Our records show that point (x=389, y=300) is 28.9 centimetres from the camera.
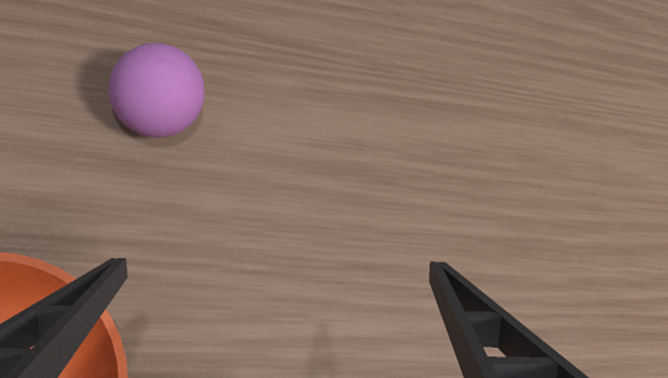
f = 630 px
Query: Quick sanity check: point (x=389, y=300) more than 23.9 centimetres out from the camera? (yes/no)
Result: Yes
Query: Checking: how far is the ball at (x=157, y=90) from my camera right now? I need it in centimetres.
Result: Around 24.6 centimetres
